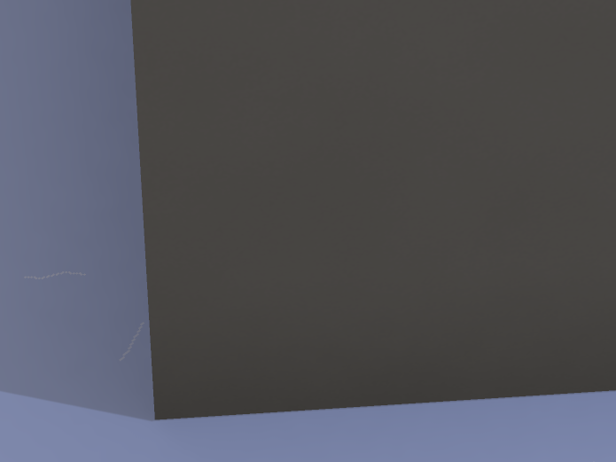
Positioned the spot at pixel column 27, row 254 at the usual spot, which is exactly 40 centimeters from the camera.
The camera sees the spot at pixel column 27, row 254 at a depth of 40 centimeters.
